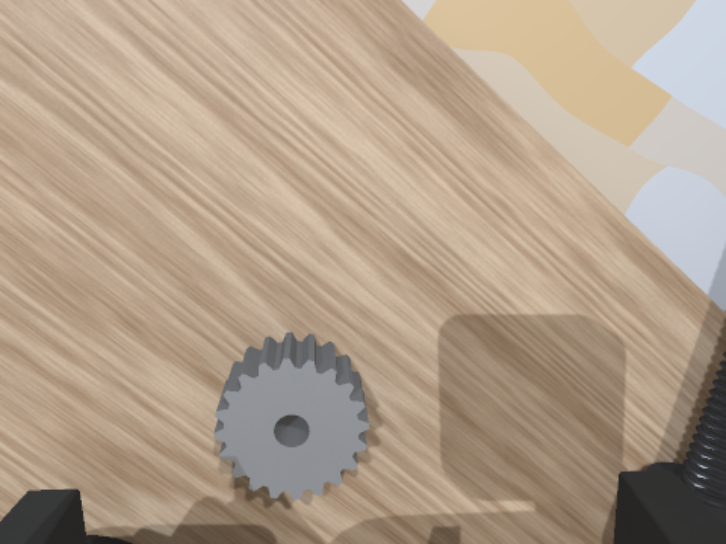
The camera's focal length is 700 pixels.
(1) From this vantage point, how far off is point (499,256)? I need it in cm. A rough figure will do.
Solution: 18 centimeters
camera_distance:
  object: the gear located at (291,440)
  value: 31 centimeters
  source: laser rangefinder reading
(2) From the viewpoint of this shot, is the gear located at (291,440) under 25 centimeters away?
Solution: No
